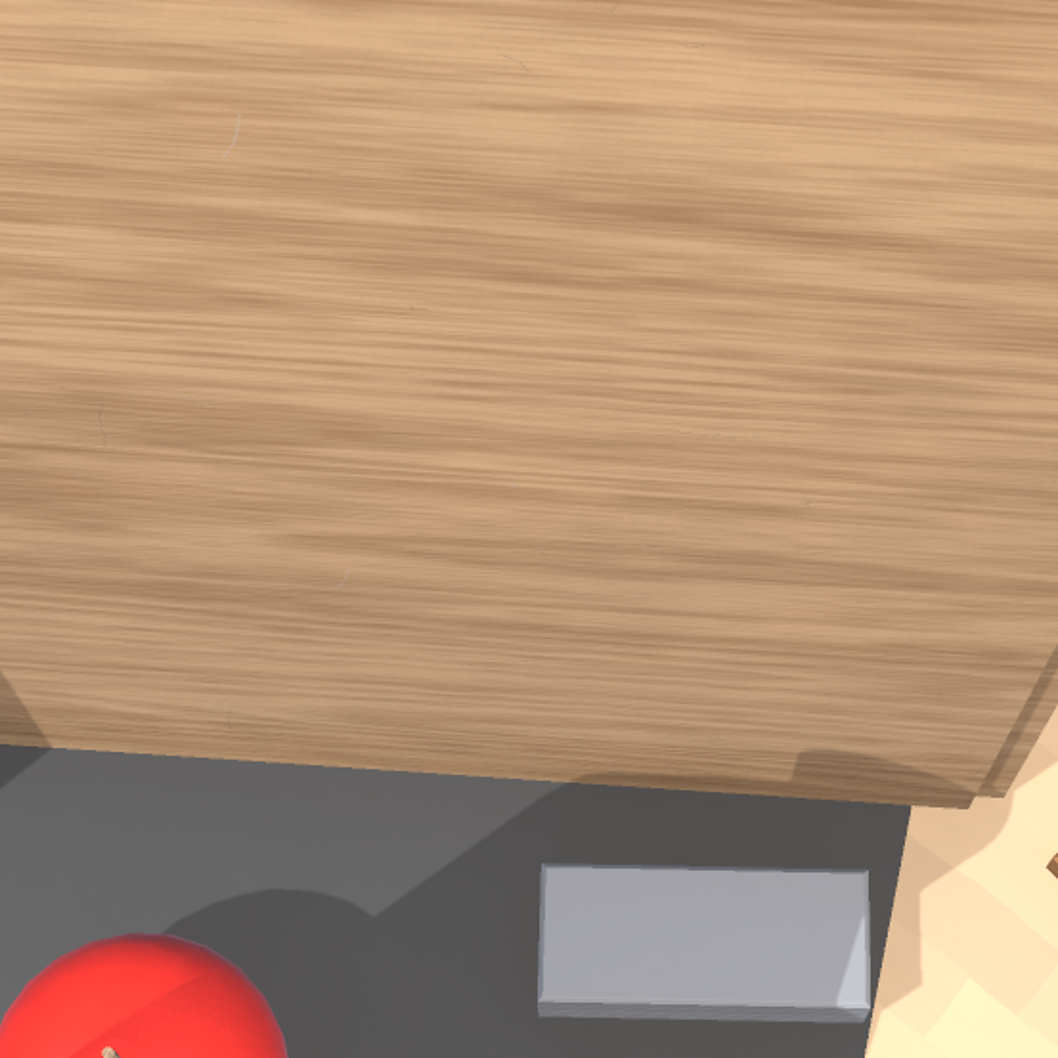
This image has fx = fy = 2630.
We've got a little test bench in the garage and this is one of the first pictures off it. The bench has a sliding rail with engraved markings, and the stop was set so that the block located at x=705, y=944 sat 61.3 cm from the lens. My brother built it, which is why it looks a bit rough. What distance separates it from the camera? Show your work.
Depth ≈ 61.3 cm (as stated)
So the depth is 61.3 cm.
